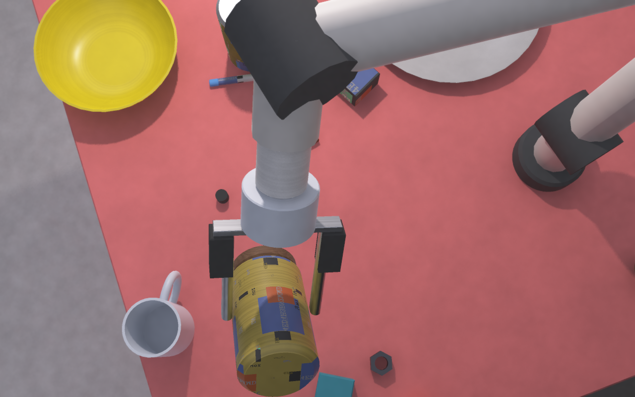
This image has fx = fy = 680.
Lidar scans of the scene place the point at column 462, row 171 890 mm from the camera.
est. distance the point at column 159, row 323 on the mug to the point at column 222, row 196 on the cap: 176 mm
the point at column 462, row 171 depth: 890 mm
